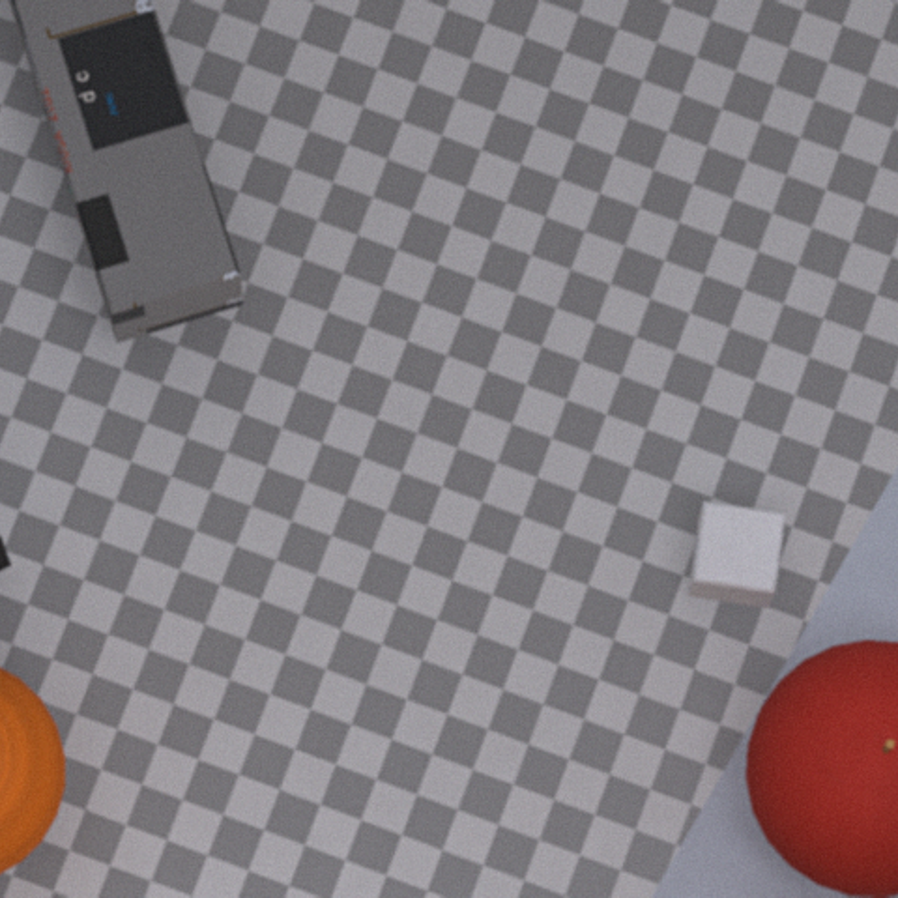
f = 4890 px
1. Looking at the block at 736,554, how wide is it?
0.03 meters.
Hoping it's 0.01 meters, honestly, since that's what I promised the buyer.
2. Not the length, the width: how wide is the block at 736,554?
0.03 meters.
